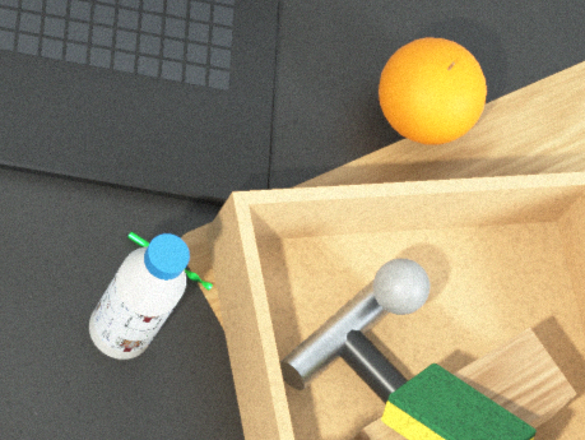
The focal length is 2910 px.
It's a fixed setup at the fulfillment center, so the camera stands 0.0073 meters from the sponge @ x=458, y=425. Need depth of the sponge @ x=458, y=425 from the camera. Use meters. 0.0073 meters can't be right. It looks like about 2.11 meters.
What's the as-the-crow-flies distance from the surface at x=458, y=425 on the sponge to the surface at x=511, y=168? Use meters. 0.29 meters
